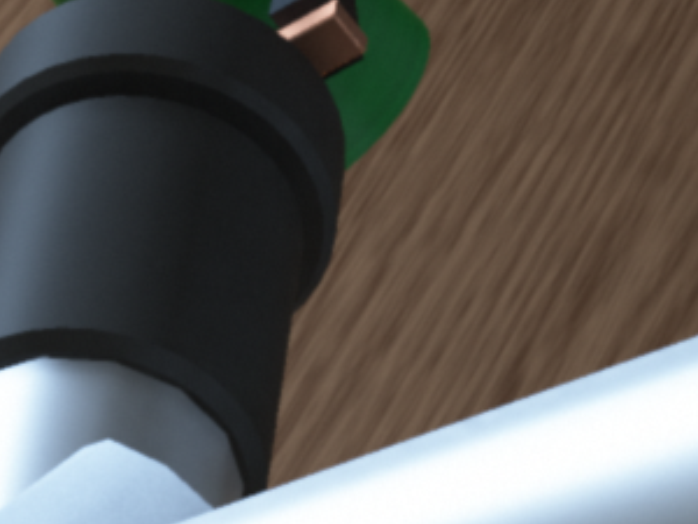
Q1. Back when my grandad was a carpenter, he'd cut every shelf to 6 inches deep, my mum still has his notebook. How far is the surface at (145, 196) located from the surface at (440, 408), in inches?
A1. The distance is about 66.5 inches.

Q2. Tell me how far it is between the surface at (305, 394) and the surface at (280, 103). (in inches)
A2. They're about 65.5 inches apart.

